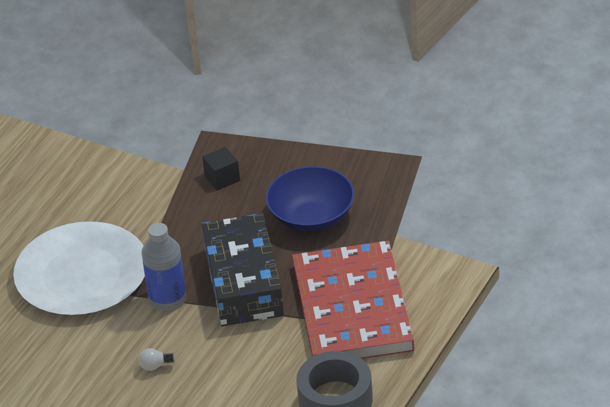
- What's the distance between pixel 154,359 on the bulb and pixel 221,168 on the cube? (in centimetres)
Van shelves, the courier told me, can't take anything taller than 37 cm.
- About 43 cm.
